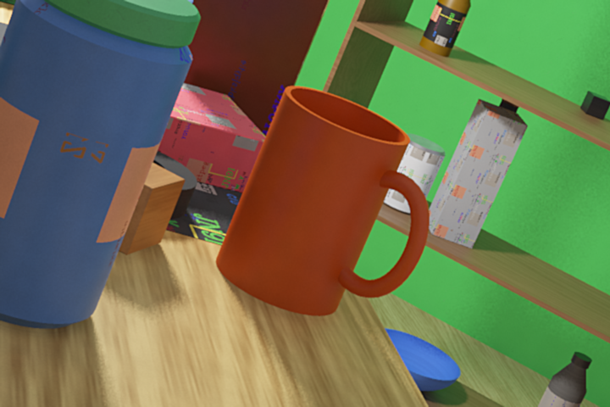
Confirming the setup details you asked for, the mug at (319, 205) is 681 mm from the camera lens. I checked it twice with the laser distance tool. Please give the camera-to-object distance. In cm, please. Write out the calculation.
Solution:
Distance from the camera ≈ 68.1 cm (given)
No estimate is needed, so the answer is 68.1 cm.
